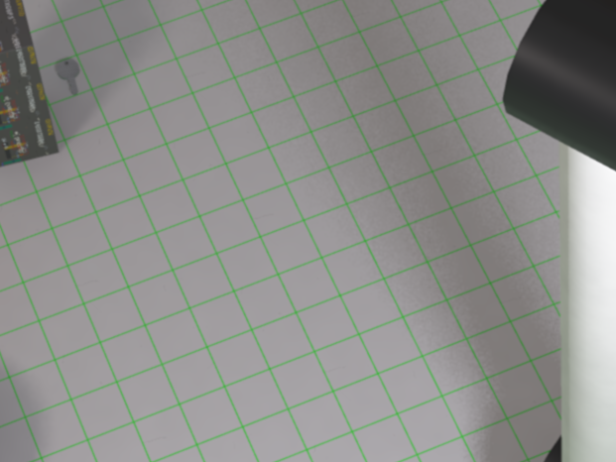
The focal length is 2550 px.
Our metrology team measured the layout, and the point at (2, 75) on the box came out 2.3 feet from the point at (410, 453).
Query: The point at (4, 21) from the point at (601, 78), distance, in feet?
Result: 4.4 feet
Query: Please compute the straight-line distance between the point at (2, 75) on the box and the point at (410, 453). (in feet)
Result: 2.3 feet
